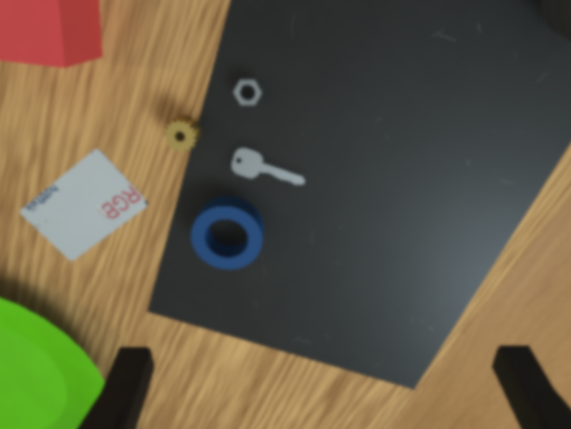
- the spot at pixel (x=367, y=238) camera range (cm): 36.1
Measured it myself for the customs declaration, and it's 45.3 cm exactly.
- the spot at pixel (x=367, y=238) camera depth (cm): 45.3
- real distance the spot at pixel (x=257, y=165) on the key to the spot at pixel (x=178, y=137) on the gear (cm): 7.2
